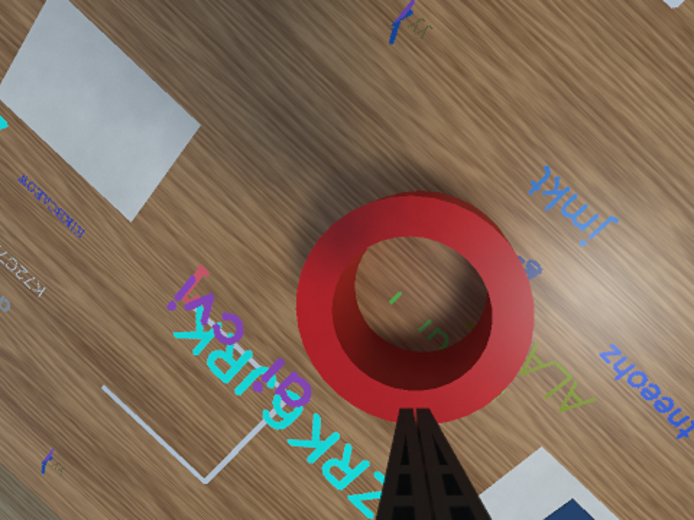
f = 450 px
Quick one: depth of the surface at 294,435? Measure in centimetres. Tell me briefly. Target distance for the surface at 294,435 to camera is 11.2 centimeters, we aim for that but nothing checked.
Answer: The distance between the lens and the surface at 294,435 is 29.6 centimetres.
